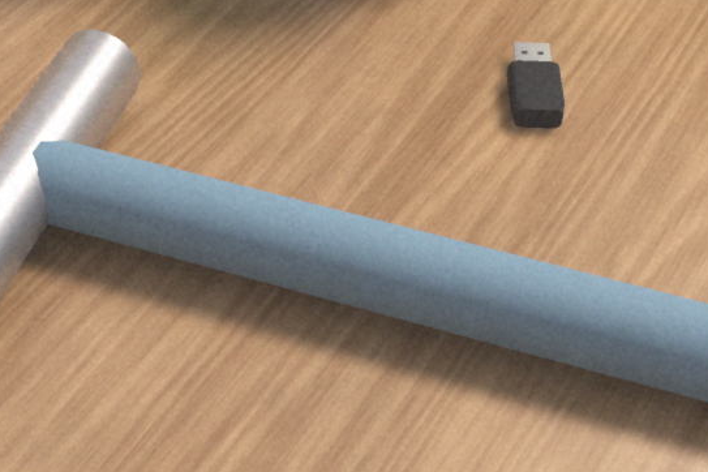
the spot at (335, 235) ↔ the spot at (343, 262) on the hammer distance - 0.8 cm.
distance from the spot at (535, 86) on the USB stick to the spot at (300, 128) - 7.6 cm.
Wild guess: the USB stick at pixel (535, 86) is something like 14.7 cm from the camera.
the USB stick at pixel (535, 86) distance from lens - 45.2 cm.
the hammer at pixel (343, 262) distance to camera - 37.4 cm.
